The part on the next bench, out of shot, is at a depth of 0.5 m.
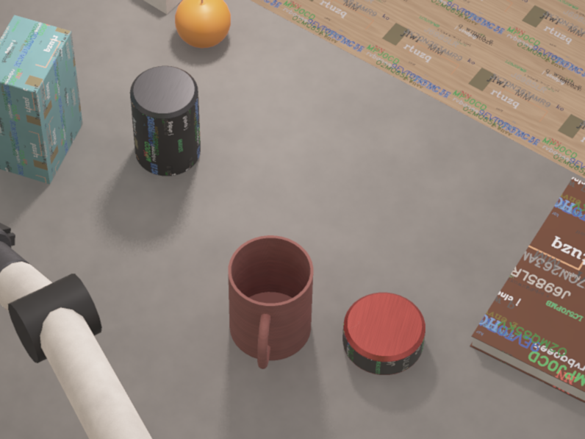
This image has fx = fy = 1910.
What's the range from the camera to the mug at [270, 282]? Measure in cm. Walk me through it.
Actual size ≈ 8.4 cm
Opposite edges: (228, 302), (311, 302)
Size in pixels = 311 − 228 = 83 px
Distance from the camera = focal length × actual size ÷ size in pixels = 1910 × 8.4 ÷ 83 = 193.3 cm
